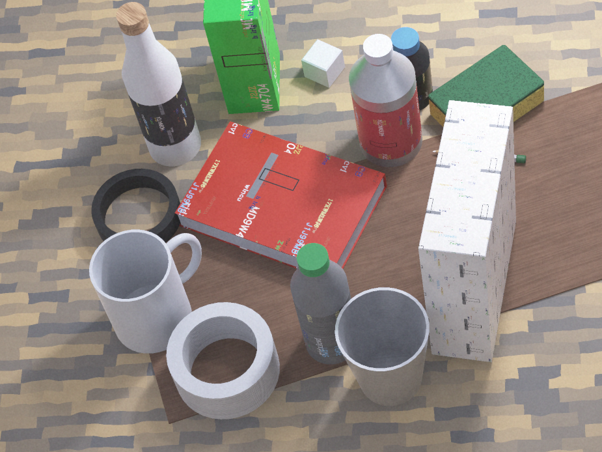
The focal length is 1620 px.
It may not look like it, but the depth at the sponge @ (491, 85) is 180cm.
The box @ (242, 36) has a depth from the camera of 175cm.
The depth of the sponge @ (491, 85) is 180cm.
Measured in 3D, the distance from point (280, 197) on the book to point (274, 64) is 18cm.
